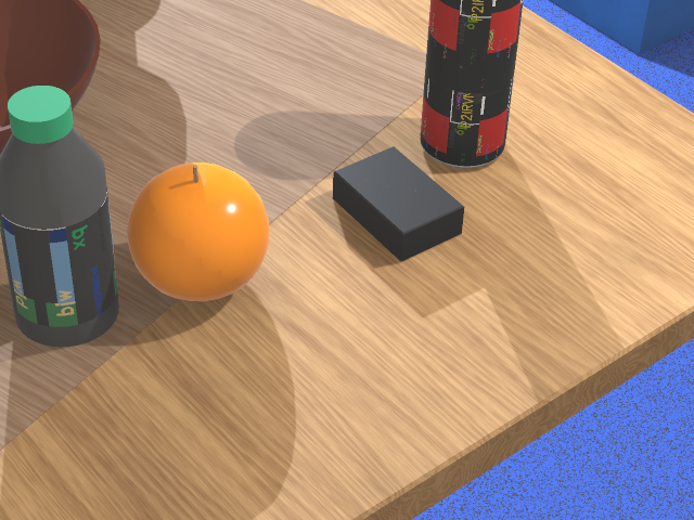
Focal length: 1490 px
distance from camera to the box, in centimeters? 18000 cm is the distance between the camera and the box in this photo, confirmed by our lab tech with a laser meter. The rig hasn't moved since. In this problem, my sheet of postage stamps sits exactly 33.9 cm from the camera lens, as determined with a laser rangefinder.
That 18000 cm doesn't fit this picture. I'd estimate 85.2 cm.

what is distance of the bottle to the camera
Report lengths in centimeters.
It's 73.3 cm away.

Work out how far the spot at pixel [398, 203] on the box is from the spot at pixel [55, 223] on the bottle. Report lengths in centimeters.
Roughly 21.1 cm.

